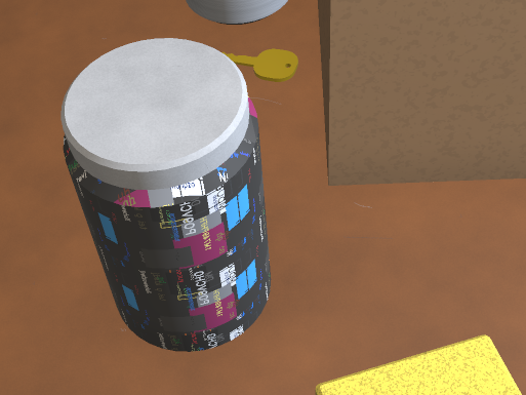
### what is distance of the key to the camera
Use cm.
Approx. 56.7 cm

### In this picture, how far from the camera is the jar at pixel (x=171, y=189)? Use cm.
Approx. 34.5 cm

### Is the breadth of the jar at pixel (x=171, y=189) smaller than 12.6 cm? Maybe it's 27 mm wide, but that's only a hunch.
Yes

